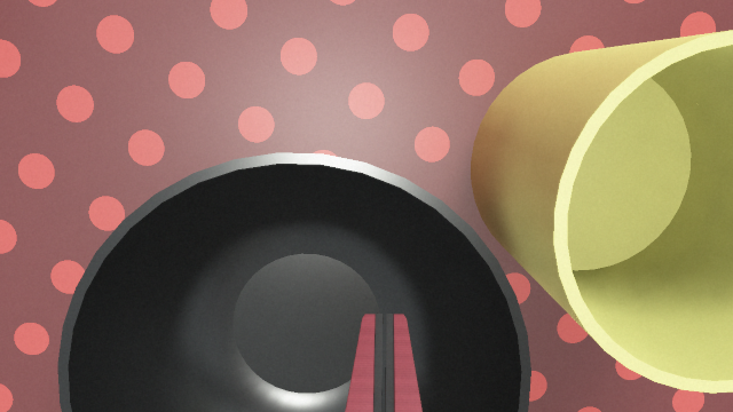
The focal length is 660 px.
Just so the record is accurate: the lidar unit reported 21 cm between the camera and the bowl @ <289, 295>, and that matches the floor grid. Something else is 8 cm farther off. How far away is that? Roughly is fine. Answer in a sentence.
Going by the figure you gave, it's 29 cm.
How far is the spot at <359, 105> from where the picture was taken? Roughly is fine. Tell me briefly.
20 cm from the camera.
